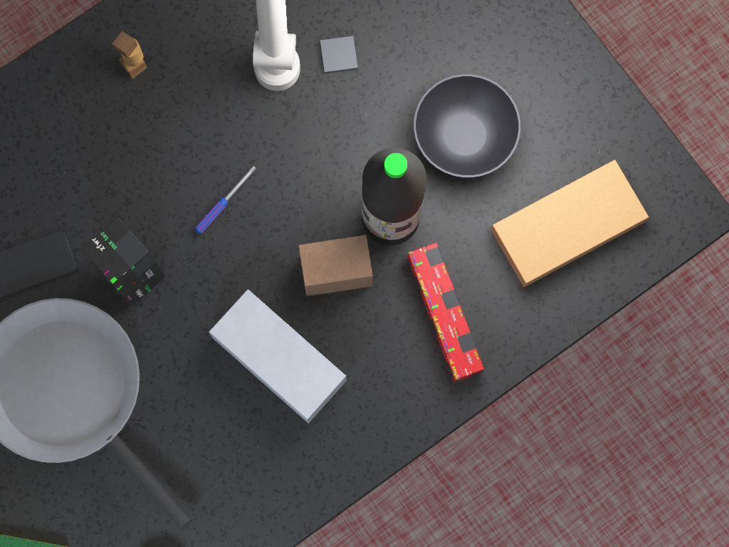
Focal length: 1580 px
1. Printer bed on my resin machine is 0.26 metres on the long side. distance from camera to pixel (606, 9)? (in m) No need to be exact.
around 3.2 metres
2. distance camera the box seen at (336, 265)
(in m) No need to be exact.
around 2.3 metres
